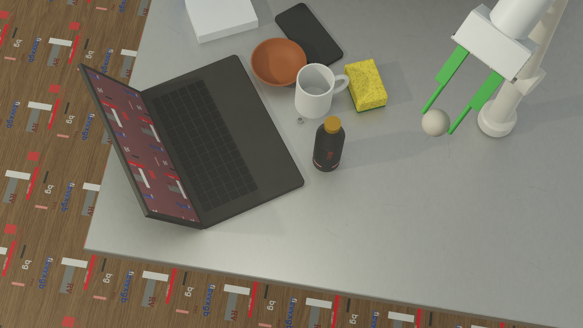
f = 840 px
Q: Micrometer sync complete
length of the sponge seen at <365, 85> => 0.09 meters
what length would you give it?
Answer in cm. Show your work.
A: Physical size = 9.0 cm (given)
Answer: 9.0 cm
